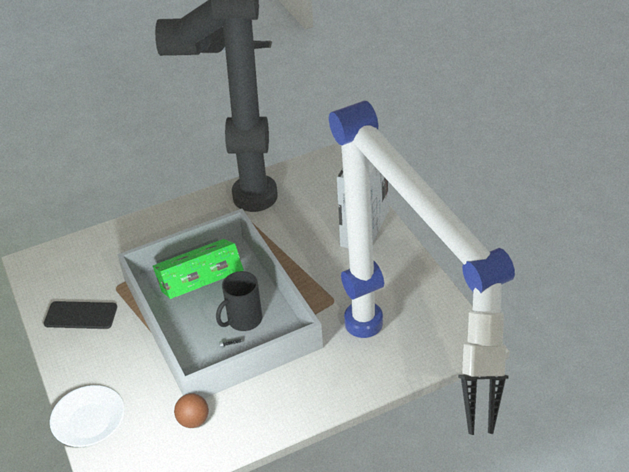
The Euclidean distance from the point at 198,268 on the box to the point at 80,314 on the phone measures 0.28 m.
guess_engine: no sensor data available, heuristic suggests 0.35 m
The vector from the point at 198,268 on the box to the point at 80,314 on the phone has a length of 0.28 m.
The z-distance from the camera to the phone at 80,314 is 2.08 m.
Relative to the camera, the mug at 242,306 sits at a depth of 1.97 m.
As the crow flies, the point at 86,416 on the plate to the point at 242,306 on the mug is 0.38 m.
